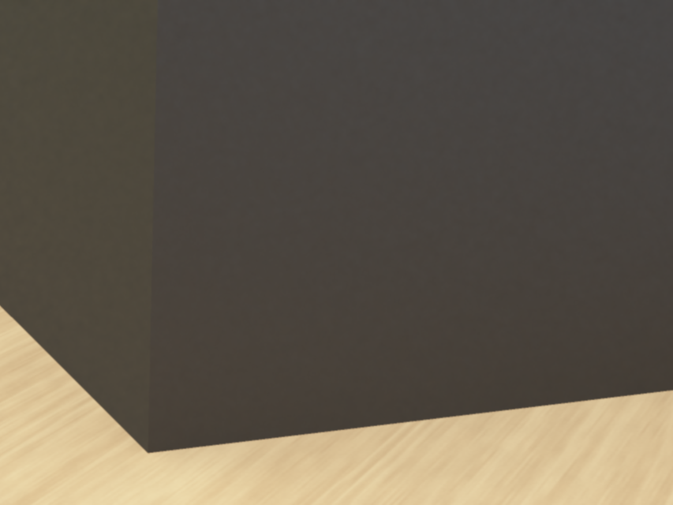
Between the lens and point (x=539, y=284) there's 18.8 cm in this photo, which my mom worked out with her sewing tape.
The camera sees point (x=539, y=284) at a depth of 18.8 cm.
